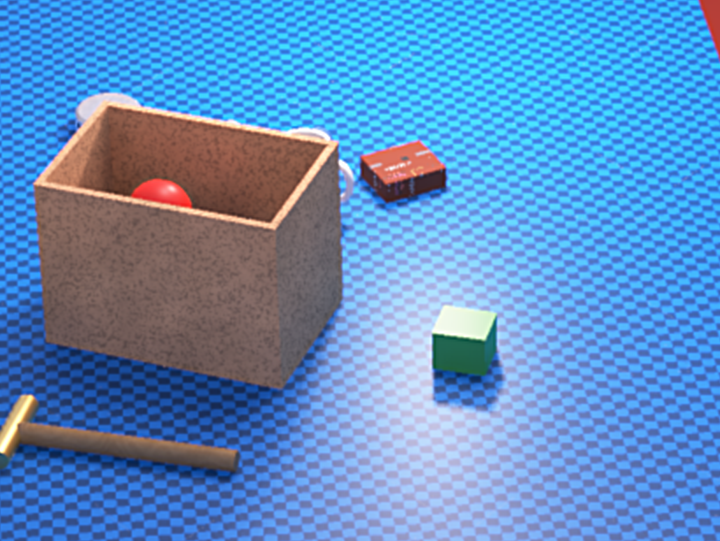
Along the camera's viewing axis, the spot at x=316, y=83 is 4.9 m out.
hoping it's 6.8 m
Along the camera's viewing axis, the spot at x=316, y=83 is 4.9 m out.
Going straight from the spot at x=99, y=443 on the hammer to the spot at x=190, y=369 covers 0.2 m.
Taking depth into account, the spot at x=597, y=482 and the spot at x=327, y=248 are 0.5 m apart.
